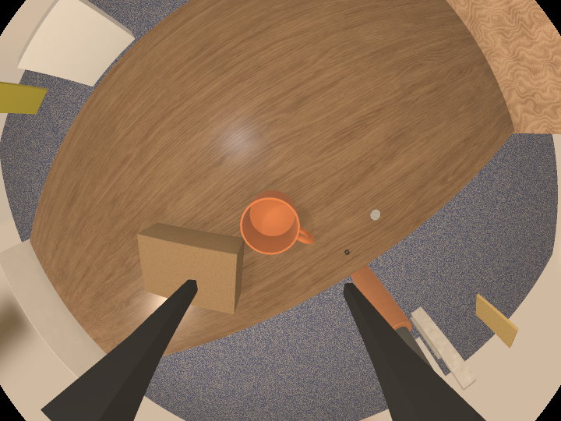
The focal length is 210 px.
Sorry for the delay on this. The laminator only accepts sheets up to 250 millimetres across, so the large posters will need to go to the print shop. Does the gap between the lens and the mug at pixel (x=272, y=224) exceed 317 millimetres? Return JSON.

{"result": true}

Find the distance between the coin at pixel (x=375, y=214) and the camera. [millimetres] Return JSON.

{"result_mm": 382}

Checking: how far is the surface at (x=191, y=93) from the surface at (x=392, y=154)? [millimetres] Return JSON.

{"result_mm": 416}

